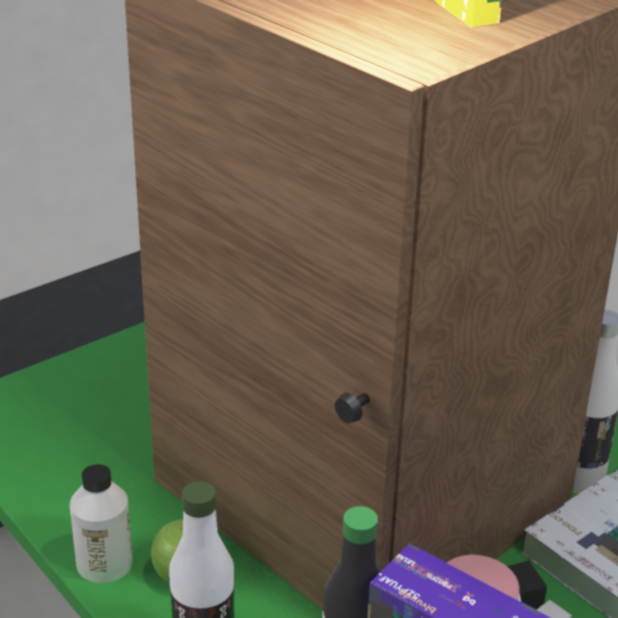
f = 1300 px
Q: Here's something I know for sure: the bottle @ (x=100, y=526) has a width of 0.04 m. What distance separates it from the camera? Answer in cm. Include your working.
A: Real size = 4.0 cm (from the question)
Edges: (73, 526), (128, 520)
Size in the image = √((128 − 73)² + (526 − 520)²) = 55 px
Distance from the camera = focal length × real size / size in the image = 1300 × 4.0 / 55 = 94.5 cm
